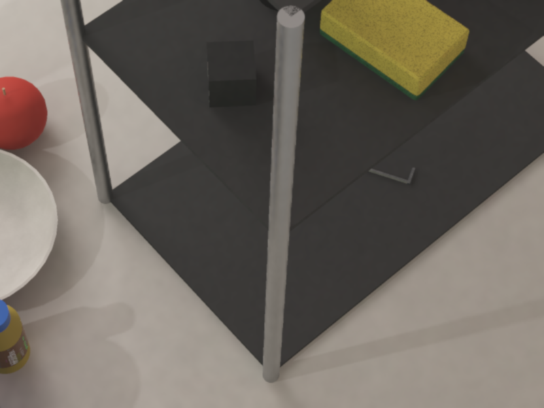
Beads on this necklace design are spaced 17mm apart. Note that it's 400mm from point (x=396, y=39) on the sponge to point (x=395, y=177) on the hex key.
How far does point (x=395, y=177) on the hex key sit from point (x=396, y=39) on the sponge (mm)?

400

